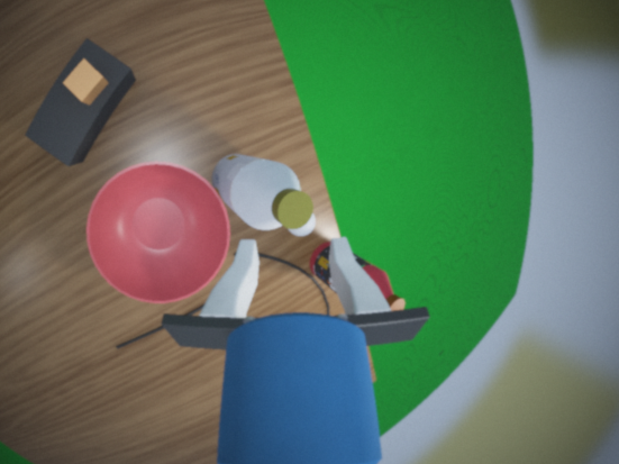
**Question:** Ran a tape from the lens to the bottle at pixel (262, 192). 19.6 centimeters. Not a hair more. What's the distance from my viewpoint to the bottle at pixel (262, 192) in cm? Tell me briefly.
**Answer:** 19.6 cm, as you mentioned.

